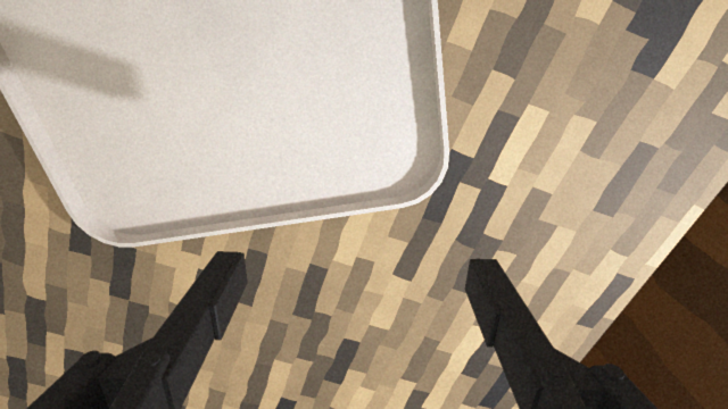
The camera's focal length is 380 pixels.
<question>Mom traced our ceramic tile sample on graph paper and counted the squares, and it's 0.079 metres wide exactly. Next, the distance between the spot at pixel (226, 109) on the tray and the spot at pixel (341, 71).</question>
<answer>0.075 metres</answer>
